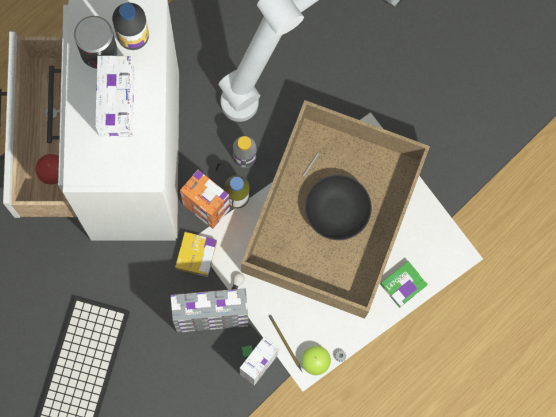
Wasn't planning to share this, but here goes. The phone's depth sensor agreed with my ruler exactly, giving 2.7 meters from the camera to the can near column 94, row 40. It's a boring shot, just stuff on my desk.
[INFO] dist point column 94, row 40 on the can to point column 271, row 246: 0.8 meters
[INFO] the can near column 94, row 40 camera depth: 2.7 meters
